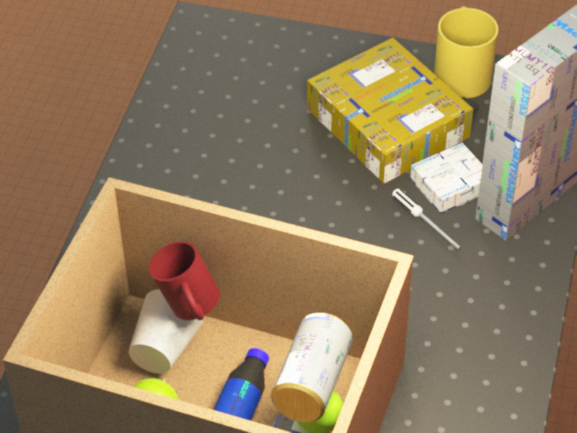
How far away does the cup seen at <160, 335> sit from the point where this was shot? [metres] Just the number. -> 1.92
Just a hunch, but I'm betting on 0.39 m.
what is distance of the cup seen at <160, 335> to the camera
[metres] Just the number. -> 1.92
